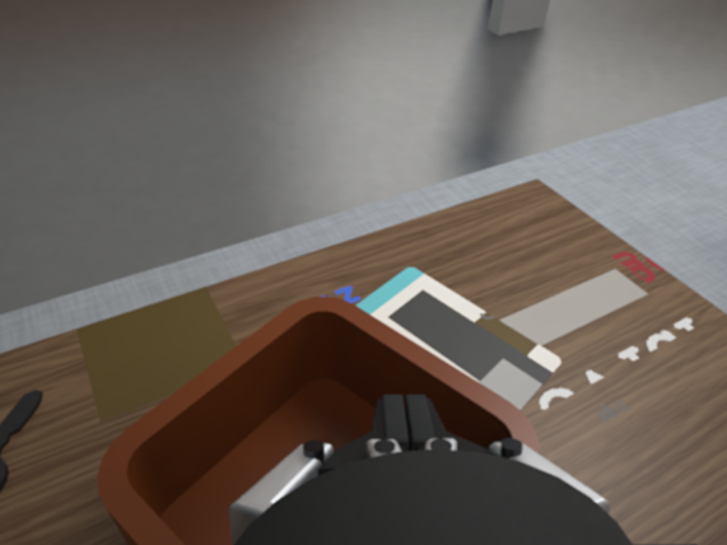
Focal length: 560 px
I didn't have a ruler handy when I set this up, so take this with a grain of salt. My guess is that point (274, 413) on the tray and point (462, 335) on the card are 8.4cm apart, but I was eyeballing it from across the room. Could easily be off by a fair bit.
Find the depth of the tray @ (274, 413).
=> 21.5cm
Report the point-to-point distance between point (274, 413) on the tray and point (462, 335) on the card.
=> 9cm
